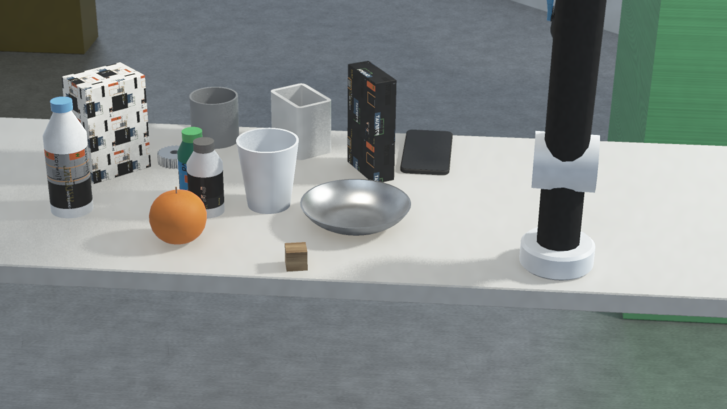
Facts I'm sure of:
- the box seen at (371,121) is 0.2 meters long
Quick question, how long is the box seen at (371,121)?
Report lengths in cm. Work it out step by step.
Real size: about 20.0 cm (given)
So the length is 20.0 cm.
